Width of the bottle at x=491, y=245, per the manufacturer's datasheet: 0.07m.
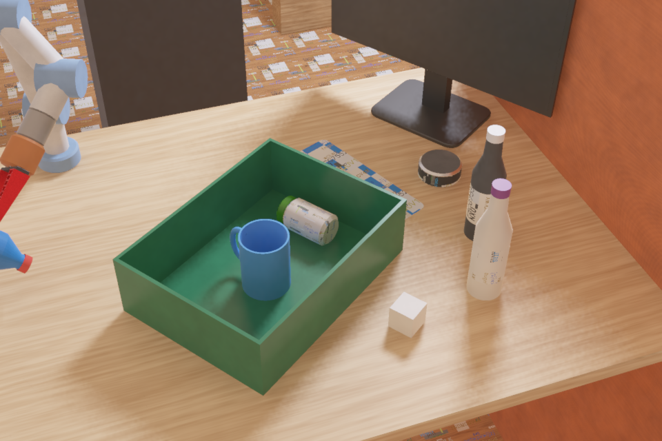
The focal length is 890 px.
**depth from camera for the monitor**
roughly 2.15m

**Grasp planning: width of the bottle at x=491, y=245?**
0.07m

